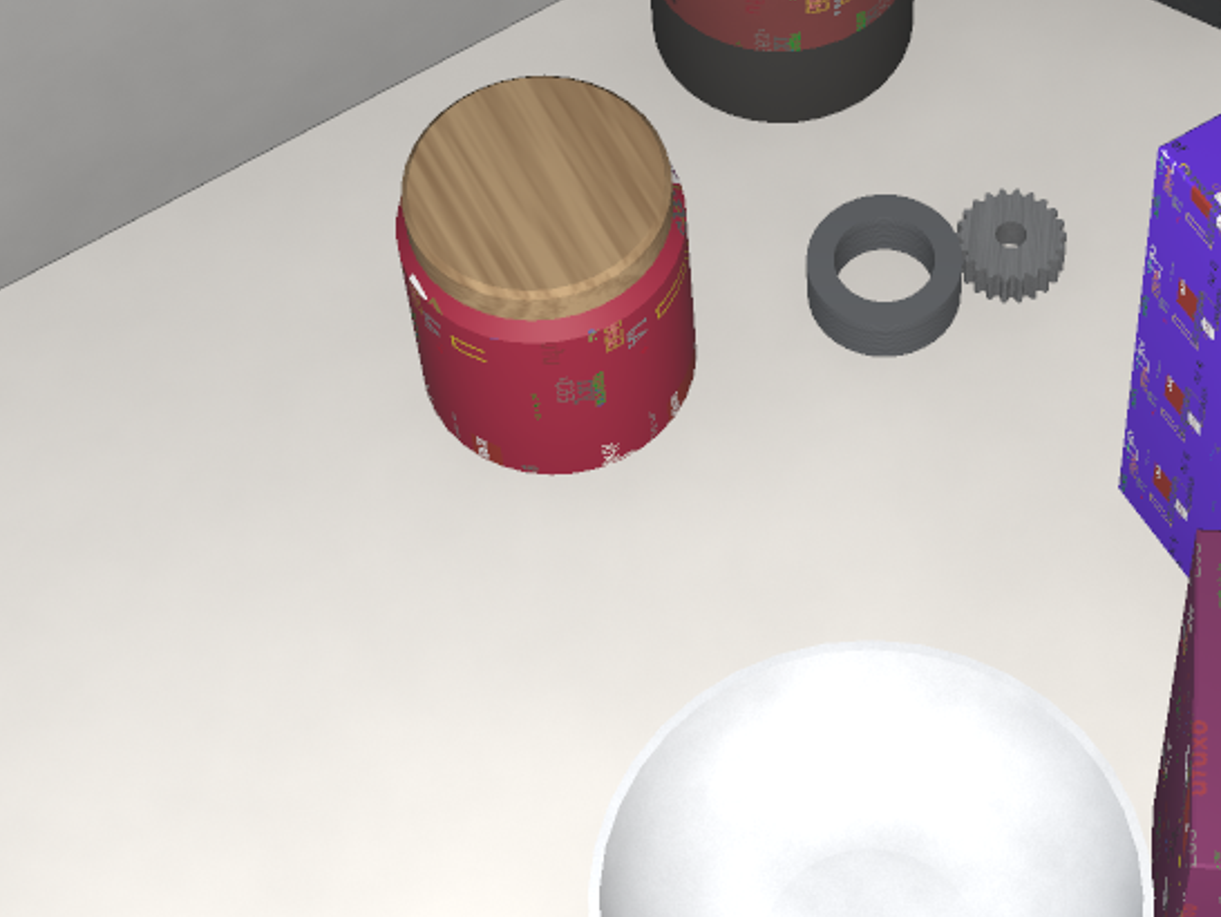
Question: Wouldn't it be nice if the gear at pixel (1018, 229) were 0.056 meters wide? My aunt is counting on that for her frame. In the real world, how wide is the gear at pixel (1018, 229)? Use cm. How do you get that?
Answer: Distance ~ 116.0 cm
Opposite edges: (961, 254), (1065, 236)
Apparent size = sqrt((1065 - 961)**2 + (254 - 236)**2) = 106 px
Focal length ~ 3650 px
Real size = distance * apparent size / focal length = 116.0 * 106 / 3650 = 3.4 cm
